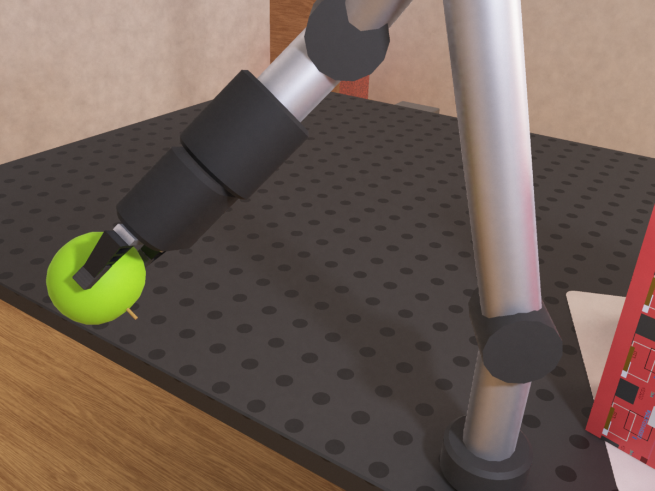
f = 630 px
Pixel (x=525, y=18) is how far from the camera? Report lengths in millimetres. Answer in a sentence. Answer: The camera is 3395 millimeters from pixel (x=525, y=18).
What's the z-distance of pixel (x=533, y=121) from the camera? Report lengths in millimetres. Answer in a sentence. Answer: Pixel (x=533, y=121) sits about 3559 millimeters away.
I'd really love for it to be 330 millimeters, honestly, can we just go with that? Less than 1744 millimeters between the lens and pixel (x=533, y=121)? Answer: no
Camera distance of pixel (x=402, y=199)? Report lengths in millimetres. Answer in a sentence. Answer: The camera is 1066 millimeters from pixel (x=402, y=199).
